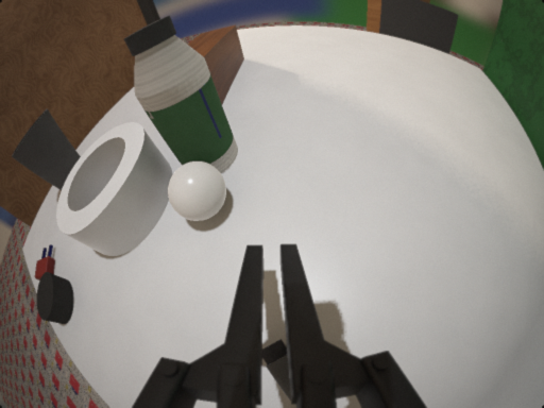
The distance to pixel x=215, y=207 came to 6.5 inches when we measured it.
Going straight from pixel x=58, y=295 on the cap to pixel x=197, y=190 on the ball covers 9.1 inches.
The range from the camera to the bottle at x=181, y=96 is 5.2 inches.
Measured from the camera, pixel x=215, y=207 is 6.5 inches away.
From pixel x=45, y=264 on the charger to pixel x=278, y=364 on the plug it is 13.9 inches.
